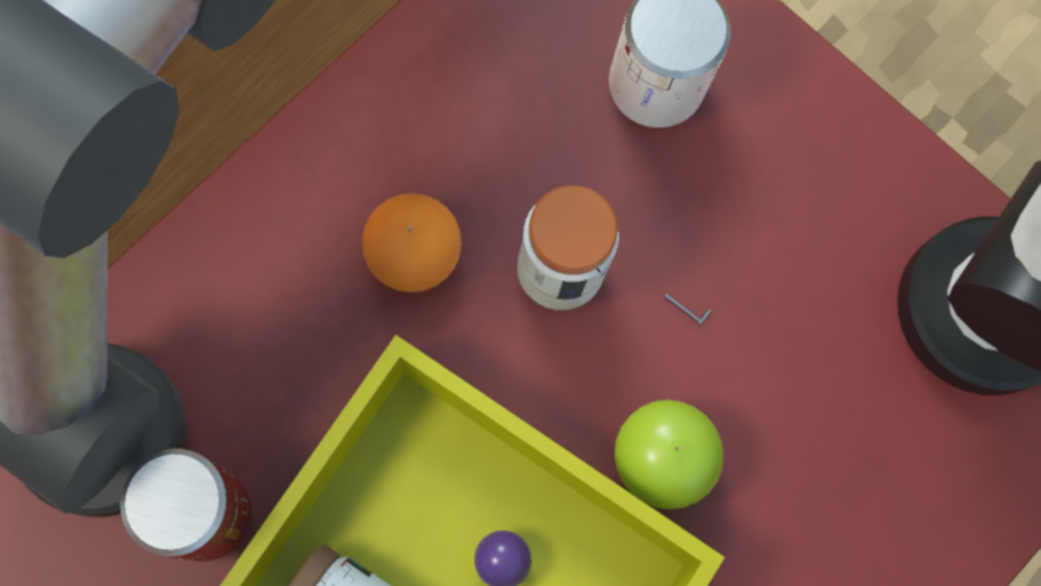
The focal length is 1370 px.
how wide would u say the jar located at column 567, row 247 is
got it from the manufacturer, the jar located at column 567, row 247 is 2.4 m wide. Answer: It looks closer to 2.4 in, so I'd double-check that 2.4 m.
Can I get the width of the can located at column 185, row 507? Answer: That'd be about 2.5 in.
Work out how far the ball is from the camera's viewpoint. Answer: The ball sits about 36.2 in away.
